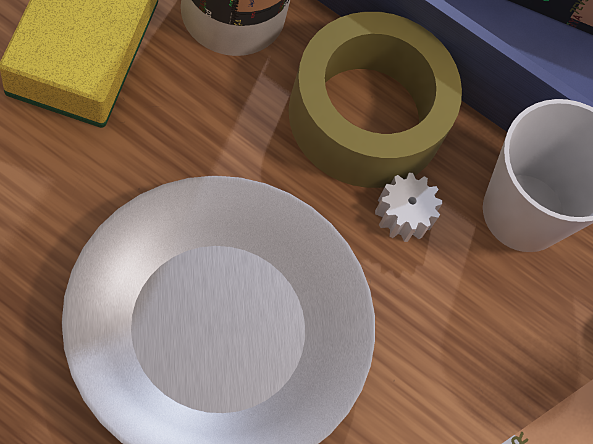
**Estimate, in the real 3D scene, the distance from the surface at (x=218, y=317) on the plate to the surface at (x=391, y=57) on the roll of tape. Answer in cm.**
22.3 centimeters.

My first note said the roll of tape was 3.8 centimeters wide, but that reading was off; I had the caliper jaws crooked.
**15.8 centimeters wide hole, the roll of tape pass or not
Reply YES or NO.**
YES.

